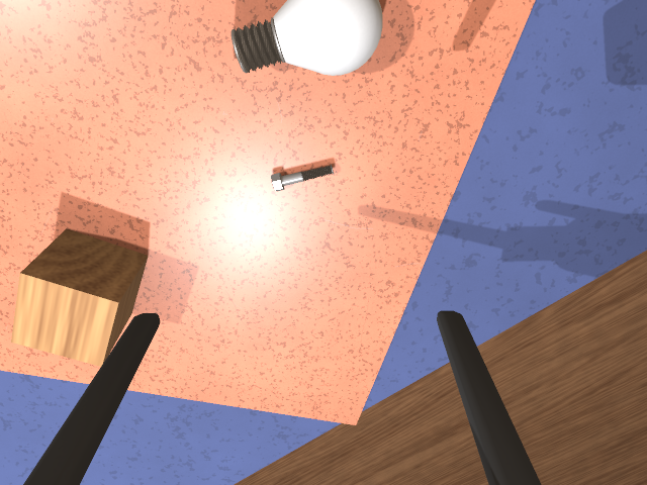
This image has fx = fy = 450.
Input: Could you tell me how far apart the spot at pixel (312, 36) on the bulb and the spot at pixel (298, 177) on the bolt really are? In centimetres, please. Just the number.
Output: 6.9
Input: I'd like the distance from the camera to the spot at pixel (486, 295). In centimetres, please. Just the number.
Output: 25.9
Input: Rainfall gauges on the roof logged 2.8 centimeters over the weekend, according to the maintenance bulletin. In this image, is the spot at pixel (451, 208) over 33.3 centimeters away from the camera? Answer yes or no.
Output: no
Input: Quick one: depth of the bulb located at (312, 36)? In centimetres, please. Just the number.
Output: 15.8
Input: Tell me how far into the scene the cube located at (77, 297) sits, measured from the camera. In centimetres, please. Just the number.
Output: 20
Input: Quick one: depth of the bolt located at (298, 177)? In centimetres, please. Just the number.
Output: 21.3
